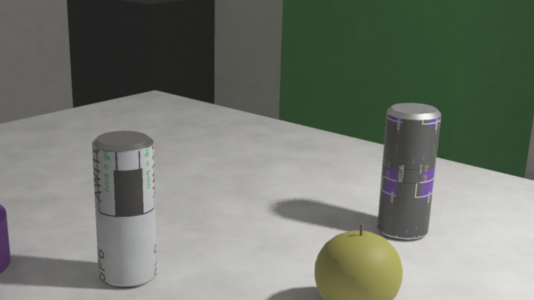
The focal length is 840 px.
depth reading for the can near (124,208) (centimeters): 71.9
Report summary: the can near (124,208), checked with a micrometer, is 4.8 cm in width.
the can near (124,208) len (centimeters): 13
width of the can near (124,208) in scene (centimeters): 4.8
